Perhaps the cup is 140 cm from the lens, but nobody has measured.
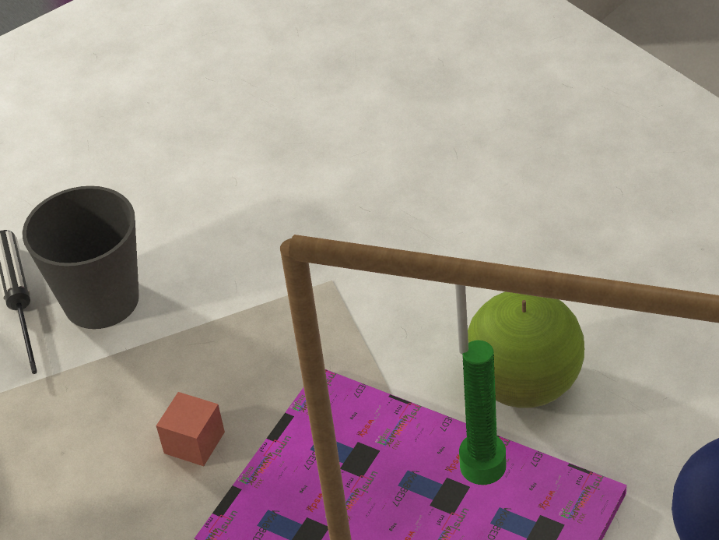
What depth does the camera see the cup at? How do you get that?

Real span ≈ 10.6 cm
Edge pixels: (76, 187), (83, 327)
Apparent span = √((83 - 76)² + (327 - 187)²) = 140 px
Focal length ≈ 1560 px
Depth = focal length × real span / apparent span = 1560 × 10.6 / 140 = 118.1 cm
